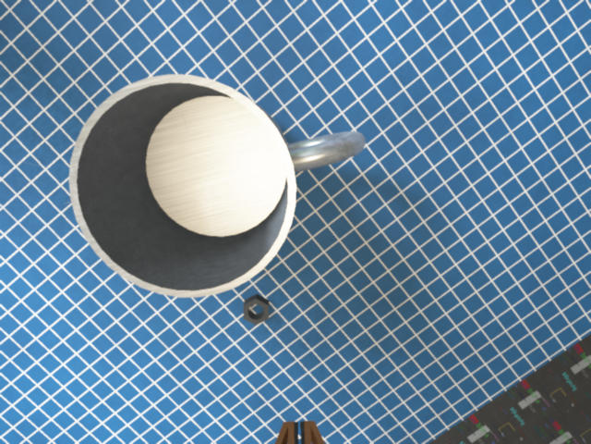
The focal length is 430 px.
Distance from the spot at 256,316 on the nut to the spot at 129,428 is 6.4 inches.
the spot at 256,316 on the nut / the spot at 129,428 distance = 6.4 inches
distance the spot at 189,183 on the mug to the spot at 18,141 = 5.3 inches
